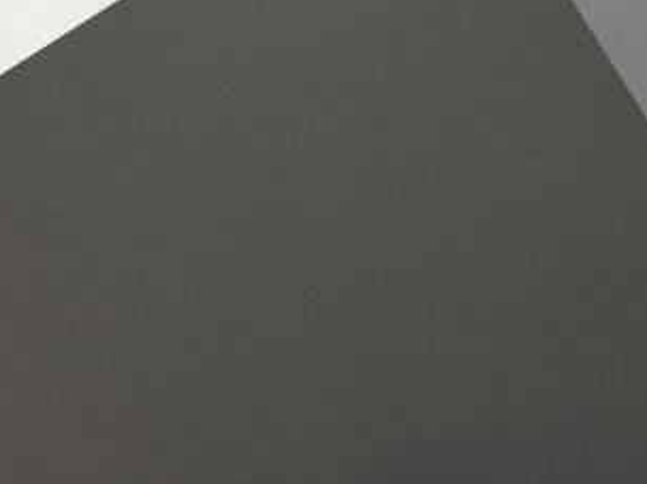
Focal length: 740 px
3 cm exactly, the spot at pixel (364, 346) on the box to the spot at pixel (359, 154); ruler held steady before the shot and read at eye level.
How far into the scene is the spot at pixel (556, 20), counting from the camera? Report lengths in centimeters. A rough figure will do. Approx. 12 cm.
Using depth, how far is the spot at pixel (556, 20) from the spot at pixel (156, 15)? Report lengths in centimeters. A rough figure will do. Approx. 6 cm.
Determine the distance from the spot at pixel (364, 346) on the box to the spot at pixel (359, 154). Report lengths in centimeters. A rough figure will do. 3 cm.
